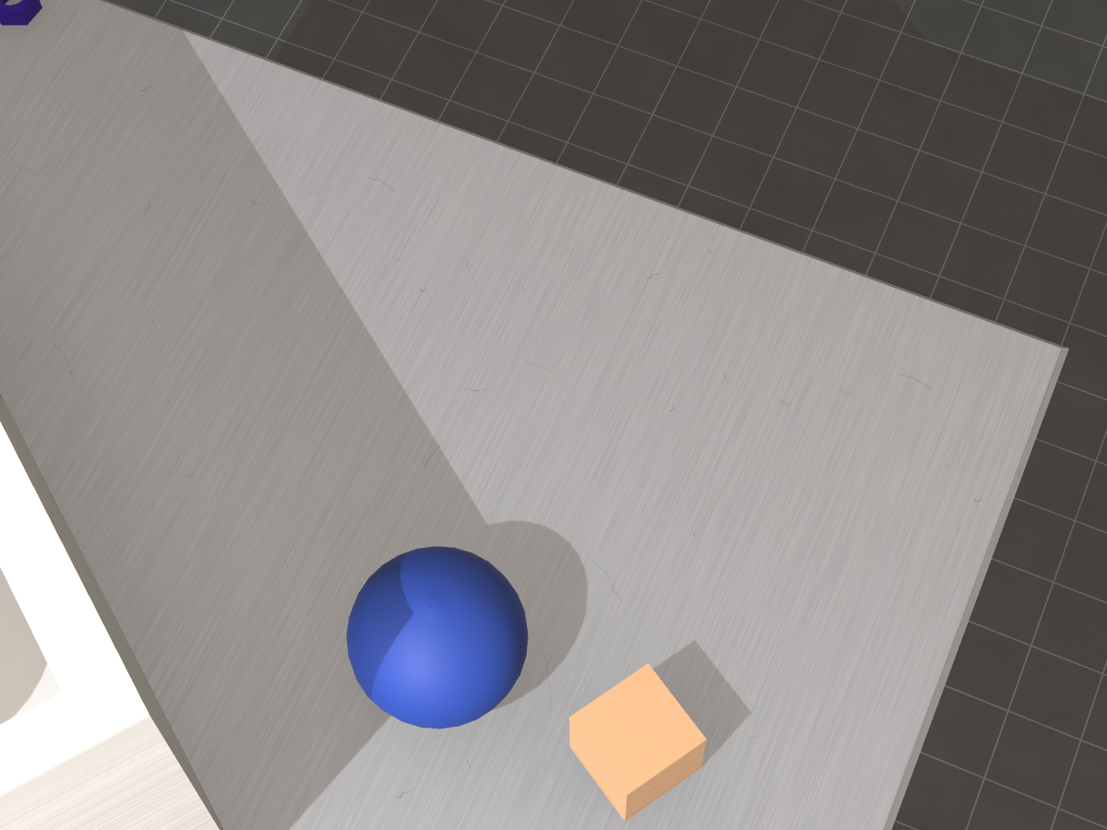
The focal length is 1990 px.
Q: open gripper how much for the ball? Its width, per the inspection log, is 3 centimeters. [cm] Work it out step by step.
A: Actual size ≈ 3.0 cm (your figure)
So the width is 3.0 cm.
